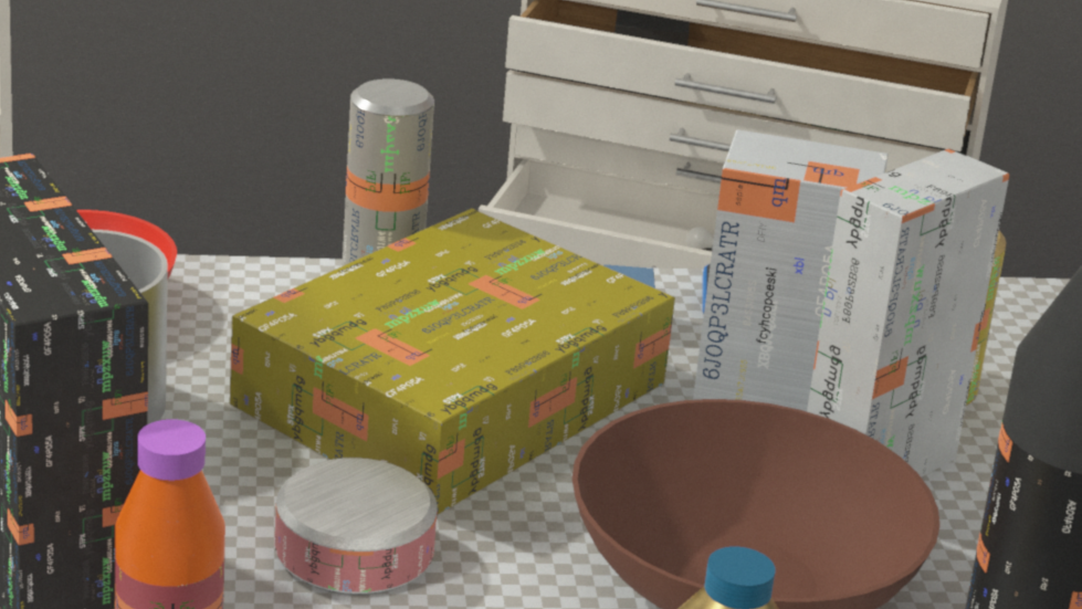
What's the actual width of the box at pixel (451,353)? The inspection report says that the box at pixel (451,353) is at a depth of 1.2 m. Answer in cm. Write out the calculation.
Distance ~ 120.0 cm (your figure)
Edges: (288, 435), (636, 280)
Apparent span = sqrt((636 - 288)**2 + (435 - 280)**2) = 381 px
Focal length ~ 2270 px
Real span = distance * apparent span / focal length = 120.0 * 381 / 2270 = 20.1 cm
